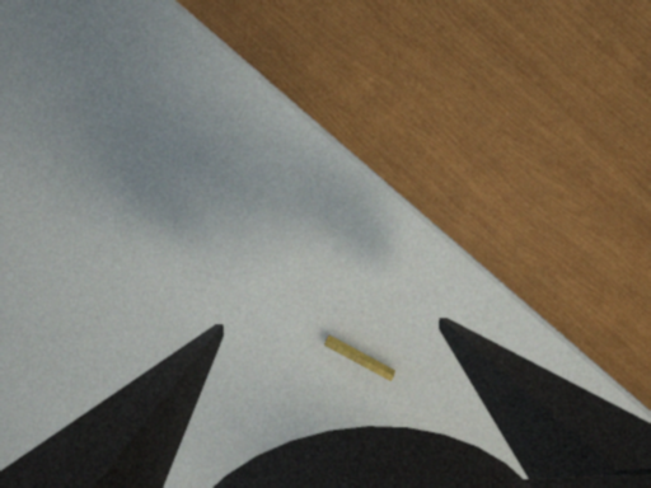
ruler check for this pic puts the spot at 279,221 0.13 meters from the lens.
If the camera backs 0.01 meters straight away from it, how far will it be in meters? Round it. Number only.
0.14

